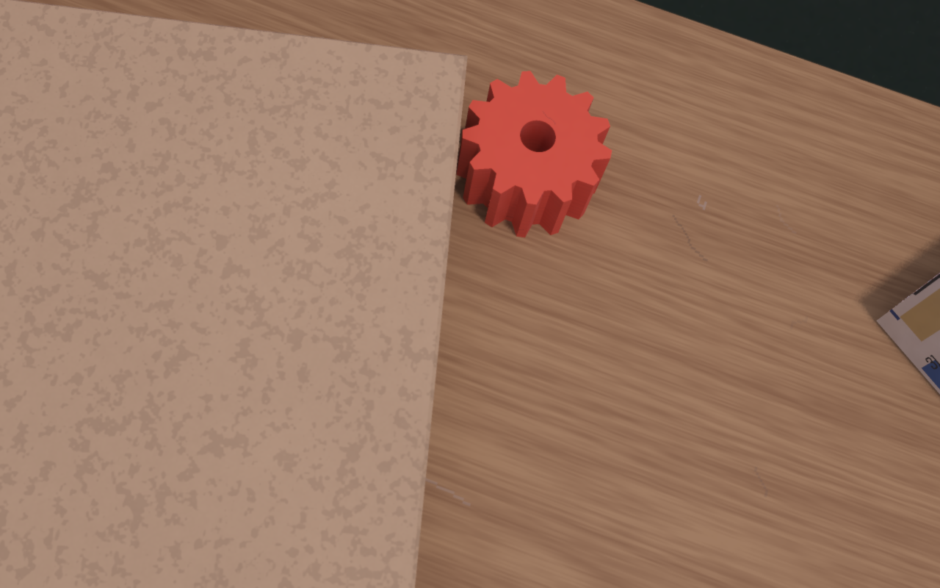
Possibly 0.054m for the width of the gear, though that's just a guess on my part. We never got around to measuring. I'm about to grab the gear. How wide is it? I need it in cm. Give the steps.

Depth ≈ 24.2 cm
Edge pixels: (465, 128), (600, 179)
Size in the image = √((600 − 465)² + (179 − 128)²) = 144 px
Focal length ≈ 1060 px
Actual size = depth × size in the image / focal length = 24.2 × 144 / 1060 = 3.3 cm
